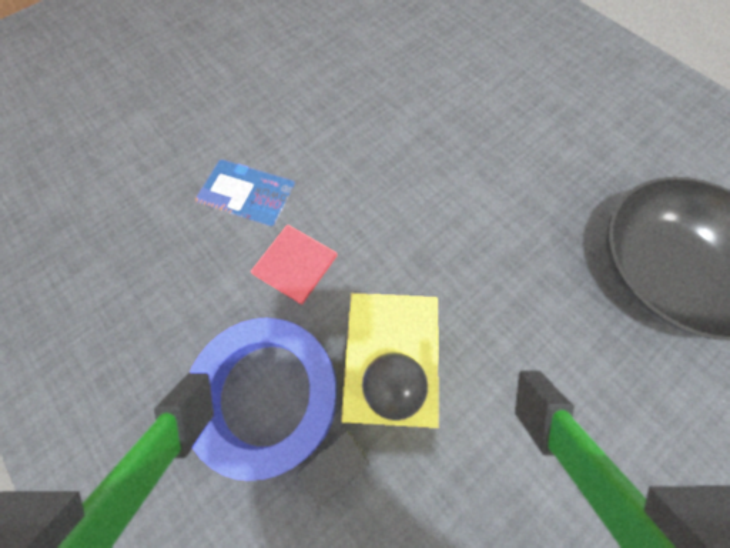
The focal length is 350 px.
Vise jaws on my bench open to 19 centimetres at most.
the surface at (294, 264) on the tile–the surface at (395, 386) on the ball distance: 16.4 centimetres
